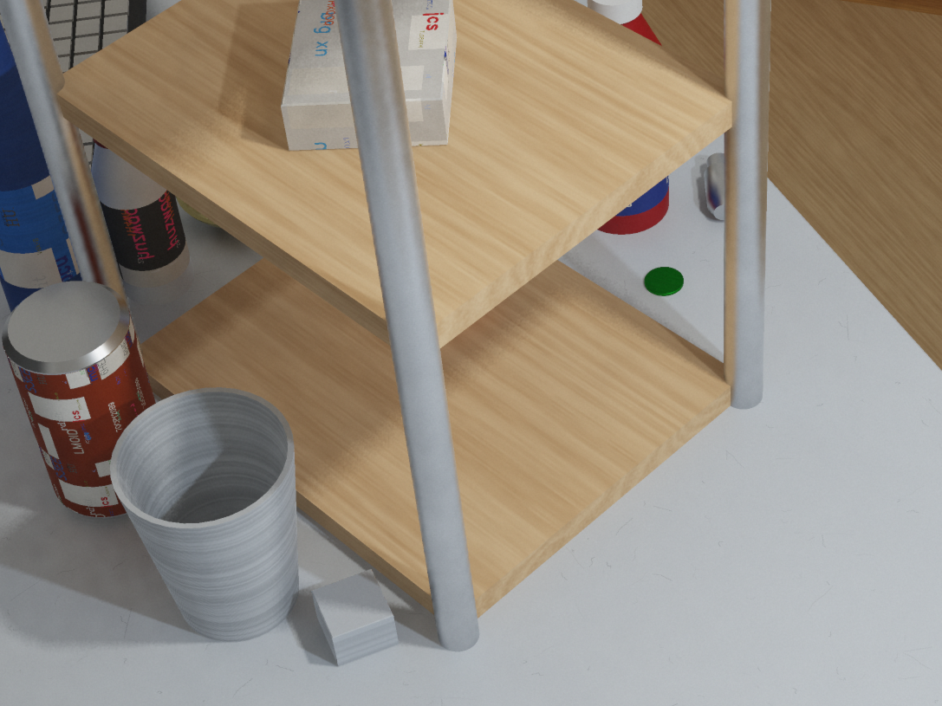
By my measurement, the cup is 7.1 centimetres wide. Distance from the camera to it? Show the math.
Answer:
True size = 7.1 cm (from the question)
Edges: (148, 552), (295, 472)
Size in the image = sqrt((295 - 148)^2 + (552 - 472)^2) = 167 px
Focal length: about 2090 px
Depth = focal length * true size / size in the image = 2090 * 7.1 / 167 = 88.9 cm
